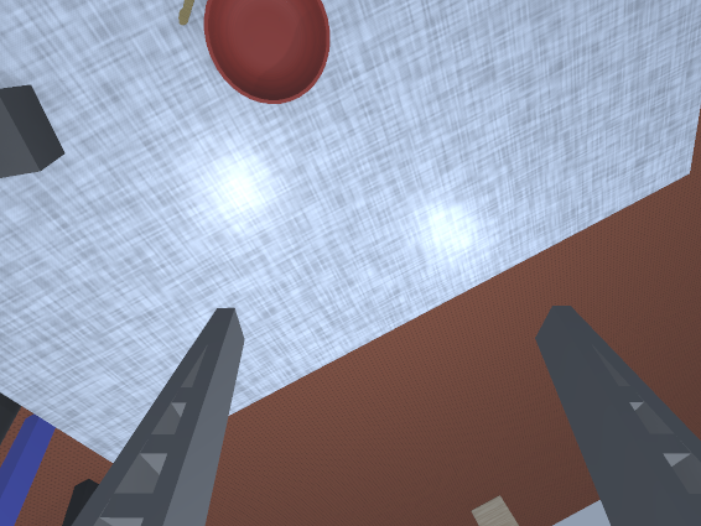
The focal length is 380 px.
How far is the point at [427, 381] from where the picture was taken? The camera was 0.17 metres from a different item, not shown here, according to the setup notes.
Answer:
1.958 metres
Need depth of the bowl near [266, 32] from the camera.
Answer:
0.304 metres
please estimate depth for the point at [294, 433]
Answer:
1.853 metres
